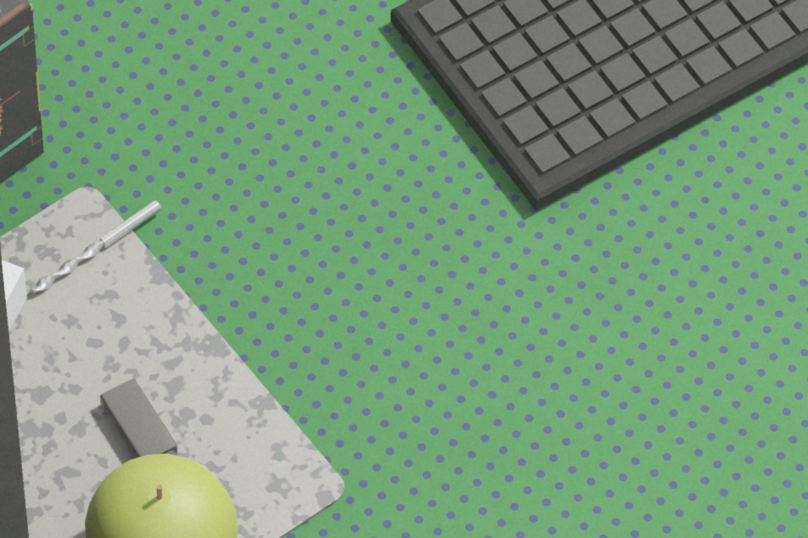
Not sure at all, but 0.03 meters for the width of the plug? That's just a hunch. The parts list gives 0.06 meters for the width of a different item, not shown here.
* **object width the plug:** 0.02 meters
